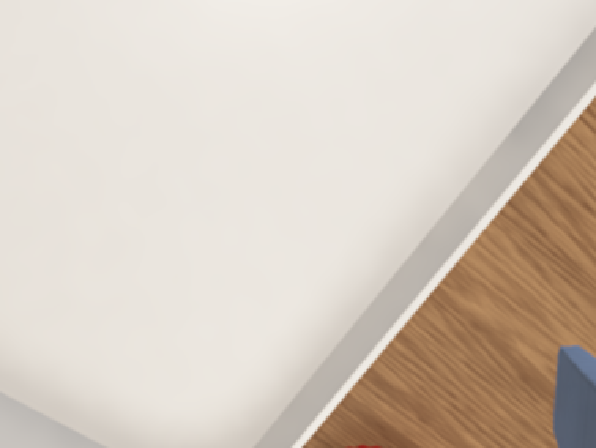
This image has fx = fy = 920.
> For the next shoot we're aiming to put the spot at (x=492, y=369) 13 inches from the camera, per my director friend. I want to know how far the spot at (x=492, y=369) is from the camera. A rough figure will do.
approx. 15 inches
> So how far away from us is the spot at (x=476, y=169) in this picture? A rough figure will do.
approx. 13 inches
